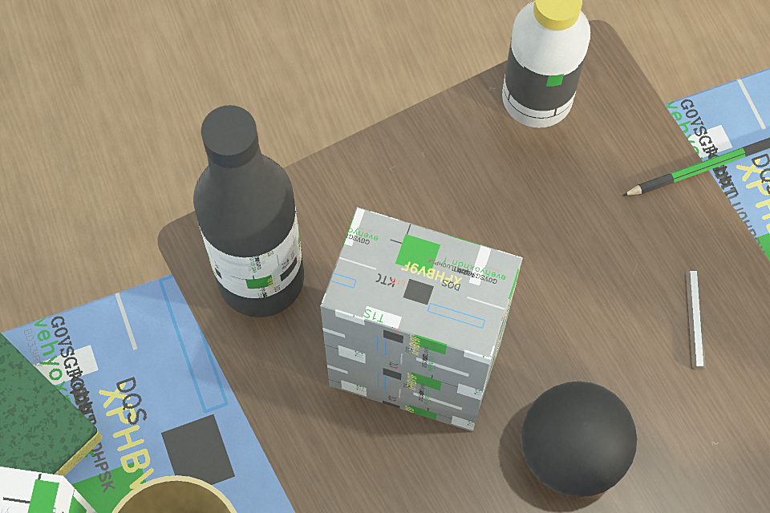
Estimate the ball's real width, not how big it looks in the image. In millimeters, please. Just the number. 71
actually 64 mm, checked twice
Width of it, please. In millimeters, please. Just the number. 64
